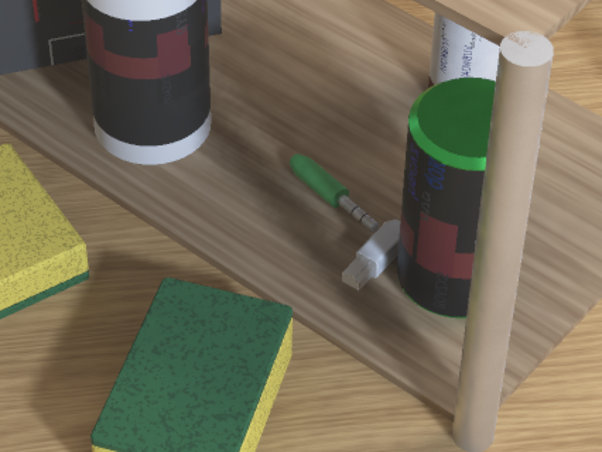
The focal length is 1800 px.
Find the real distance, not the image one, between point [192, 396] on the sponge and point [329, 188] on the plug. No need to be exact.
Around 0.18 meters.
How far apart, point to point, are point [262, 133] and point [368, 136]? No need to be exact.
Around 0.06 meters.
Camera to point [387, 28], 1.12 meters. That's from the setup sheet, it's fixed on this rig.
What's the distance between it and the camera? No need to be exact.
1.12 meters.
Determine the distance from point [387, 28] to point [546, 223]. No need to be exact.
Around 0.18 meters.
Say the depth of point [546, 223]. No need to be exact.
Around 1.01 meters.
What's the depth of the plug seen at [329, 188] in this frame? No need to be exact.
Around 1.01 meters.
